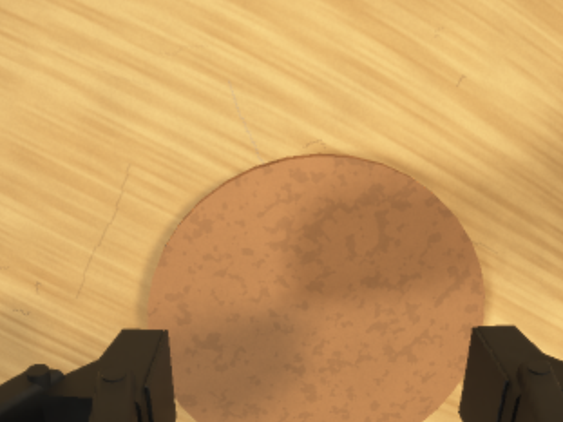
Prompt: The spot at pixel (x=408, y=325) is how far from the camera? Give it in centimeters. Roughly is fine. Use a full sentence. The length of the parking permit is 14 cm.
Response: The range from the camera to the spot at pixel (x=408, y=325) is 18 cm.

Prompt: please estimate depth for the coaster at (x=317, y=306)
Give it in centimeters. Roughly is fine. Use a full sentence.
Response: The camera is separated from the coaster at (x=317, y=306) by 17 cm.

